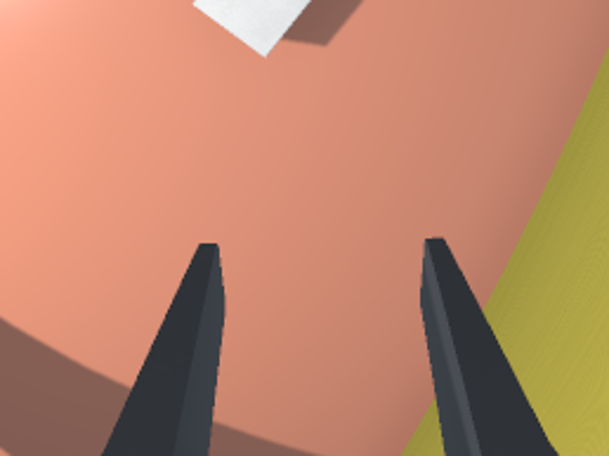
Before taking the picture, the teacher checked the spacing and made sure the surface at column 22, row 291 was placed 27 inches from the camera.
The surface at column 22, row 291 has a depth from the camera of 27 inches.
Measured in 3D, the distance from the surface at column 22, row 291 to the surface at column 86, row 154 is 7 inches.
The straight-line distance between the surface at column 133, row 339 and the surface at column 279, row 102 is 12 inches.
